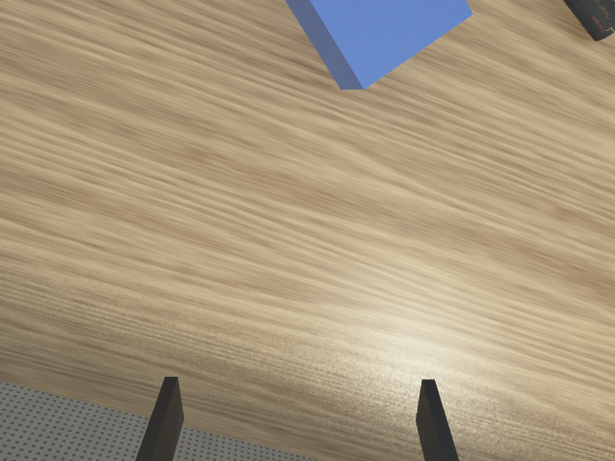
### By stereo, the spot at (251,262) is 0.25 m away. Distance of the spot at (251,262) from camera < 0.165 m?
no

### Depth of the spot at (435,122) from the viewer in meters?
0.238

